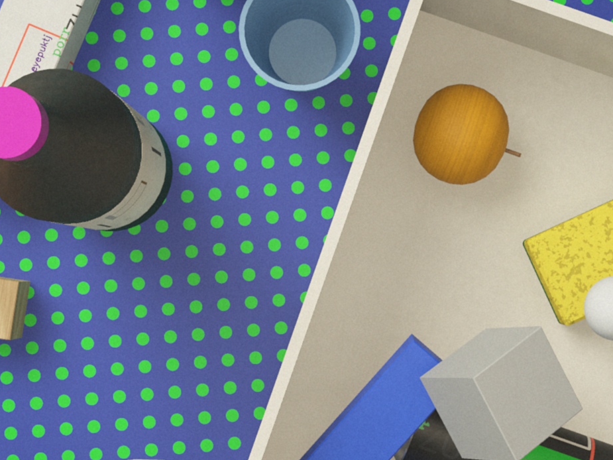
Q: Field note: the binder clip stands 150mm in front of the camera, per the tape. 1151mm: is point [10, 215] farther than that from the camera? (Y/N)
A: N
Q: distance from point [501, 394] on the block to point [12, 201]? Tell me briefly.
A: That's roughly 273mm.
